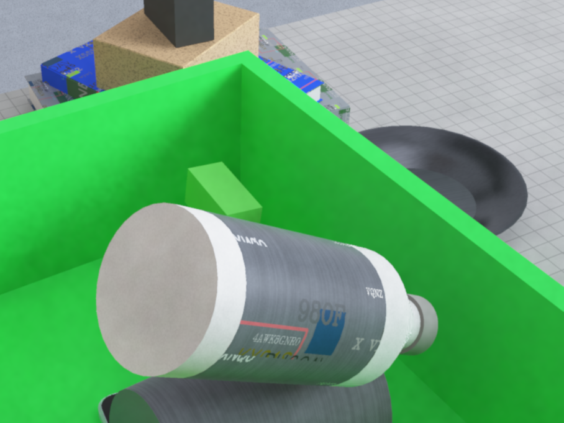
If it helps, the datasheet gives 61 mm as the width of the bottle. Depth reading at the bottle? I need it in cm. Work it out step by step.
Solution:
Physical size = 6.1 cm (from the question)
Endpoints: (262, 382), (272, 227)
Size in the image = sqrt((272 - 262)**2 + (382 - 227)**2) = 155 px
Focal length ~ 1020 px
Distance = focal length * physical size / size in the image = 1020 * 6.1 / 155 = 40.1 cm
